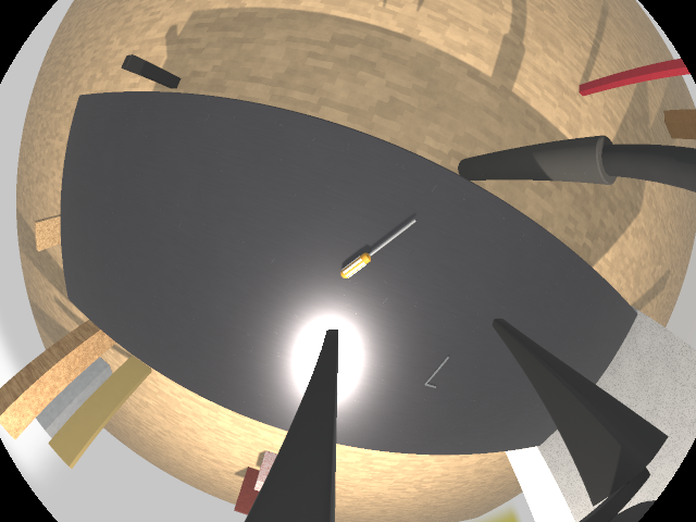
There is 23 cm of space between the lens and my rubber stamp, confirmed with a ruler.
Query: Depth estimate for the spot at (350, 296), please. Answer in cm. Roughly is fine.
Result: roughly 32 cm
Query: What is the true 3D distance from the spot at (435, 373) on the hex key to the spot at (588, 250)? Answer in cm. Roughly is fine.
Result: roughly 137 cm
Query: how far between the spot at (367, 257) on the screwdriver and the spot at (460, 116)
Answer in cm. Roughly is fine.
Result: roughly 85 cm
